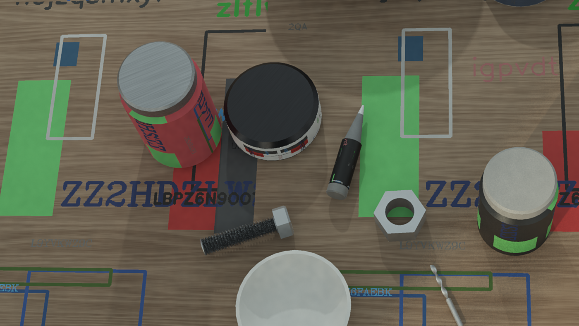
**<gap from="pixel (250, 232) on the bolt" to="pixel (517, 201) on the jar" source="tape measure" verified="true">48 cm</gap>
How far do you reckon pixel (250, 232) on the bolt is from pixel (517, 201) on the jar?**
48 cm

